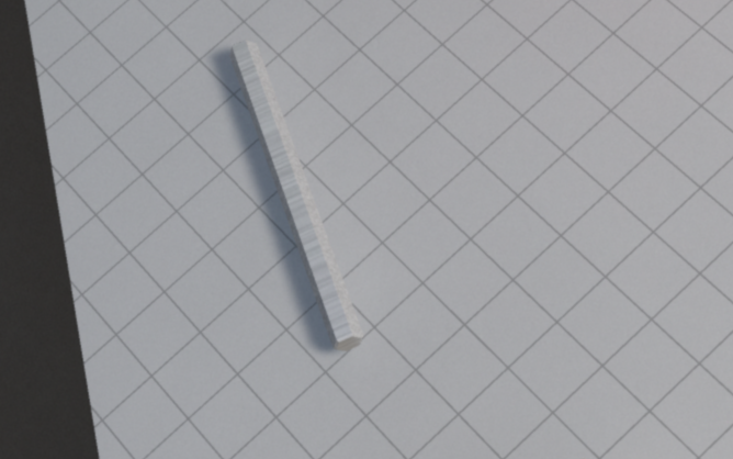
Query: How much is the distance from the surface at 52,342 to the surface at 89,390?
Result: approximately 1.3cm
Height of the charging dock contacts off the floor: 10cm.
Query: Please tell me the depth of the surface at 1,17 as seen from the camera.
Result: approximately 32.1cm
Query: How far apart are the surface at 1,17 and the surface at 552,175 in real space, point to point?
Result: approximately 10.3cm
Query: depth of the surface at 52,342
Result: approximately 29cm
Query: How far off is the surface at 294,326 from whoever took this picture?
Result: approximately 29.3cm
